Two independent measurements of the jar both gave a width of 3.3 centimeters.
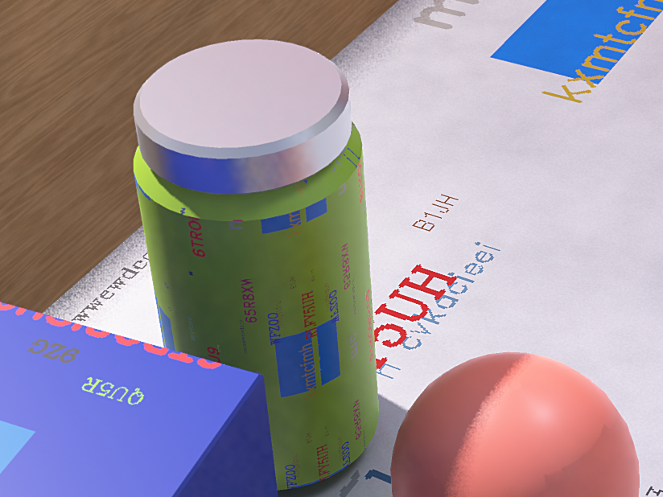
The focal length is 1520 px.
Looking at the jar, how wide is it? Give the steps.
Physical size: about 3.3 cm (your figure)
There's nothing to calculate: the width is 3.3 cm.
